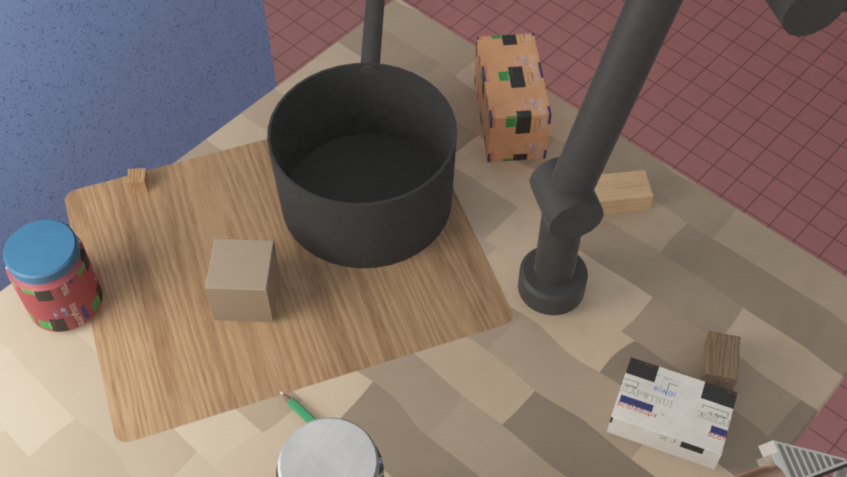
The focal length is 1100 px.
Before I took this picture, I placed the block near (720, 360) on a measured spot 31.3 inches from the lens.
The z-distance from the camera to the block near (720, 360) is 31.3 inches.
